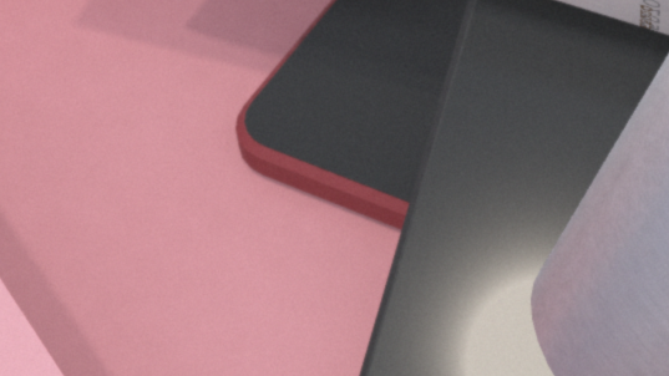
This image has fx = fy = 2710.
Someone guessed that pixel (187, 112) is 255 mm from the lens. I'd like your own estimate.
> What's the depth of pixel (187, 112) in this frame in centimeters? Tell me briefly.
Somewhere near 55.5cm.
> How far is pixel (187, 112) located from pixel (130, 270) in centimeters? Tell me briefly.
Looks like 4.2cm.
